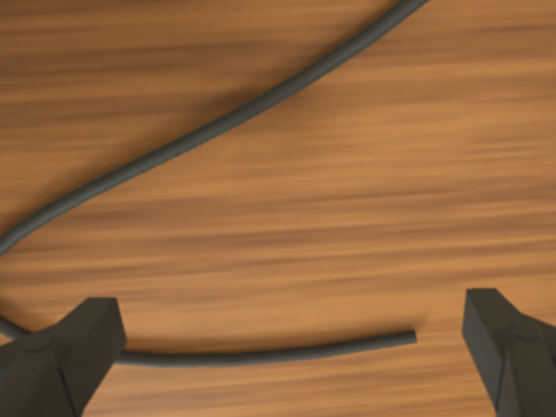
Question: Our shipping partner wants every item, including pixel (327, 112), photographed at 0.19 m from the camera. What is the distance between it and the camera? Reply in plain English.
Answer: Approximately 0.174 m.

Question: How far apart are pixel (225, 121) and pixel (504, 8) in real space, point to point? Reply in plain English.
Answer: That's roughly 0.109 m.

